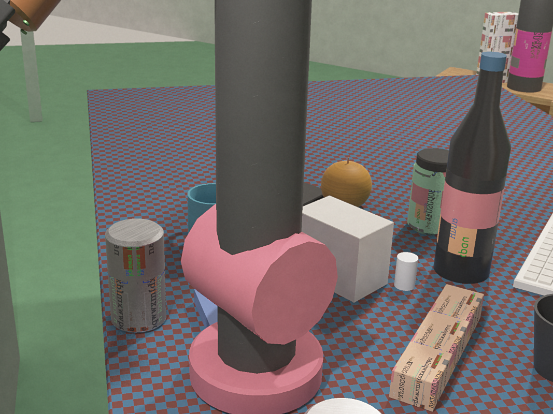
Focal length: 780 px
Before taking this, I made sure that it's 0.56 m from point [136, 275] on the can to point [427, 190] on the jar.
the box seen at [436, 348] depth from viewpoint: 1.007 m
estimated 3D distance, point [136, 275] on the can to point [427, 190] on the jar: 0.56 m
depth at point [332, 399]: 0.908 m
